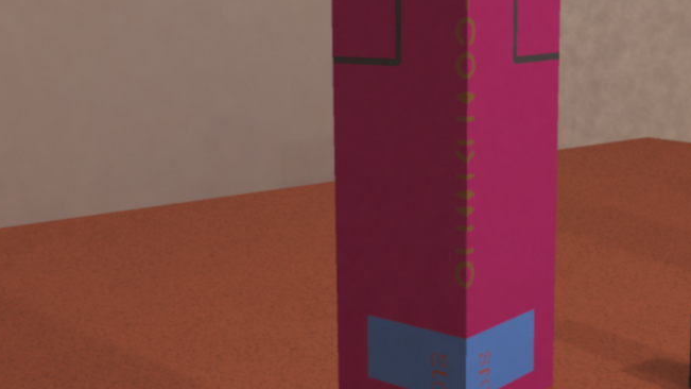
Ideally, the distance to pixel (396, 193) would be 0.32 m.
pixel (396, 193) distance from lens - 0.253 m
